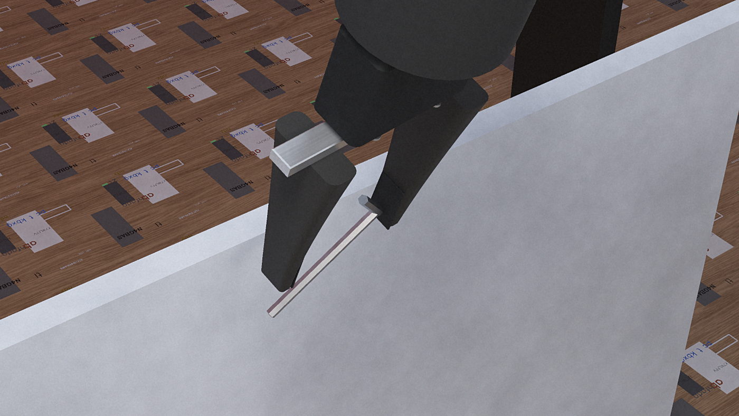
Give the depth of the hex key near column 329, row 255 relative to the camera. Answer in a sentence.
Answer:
It's 64.5 centimeters away.
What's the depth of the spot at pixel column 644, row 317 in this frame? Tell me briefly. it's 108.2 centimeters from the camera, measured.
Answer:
108.2 centimeters.
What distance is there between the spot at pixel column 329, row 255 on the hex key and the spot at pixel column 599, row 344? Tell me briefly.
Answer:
46.3 centimeters
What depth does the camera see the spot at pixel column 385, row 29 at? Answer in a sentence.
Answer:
That's 48.6 centimeters.
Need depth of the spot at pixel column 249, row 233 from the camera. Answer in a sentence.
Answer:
The camera is 75.6 centimeters from the spot at pixel column 249, row 233.
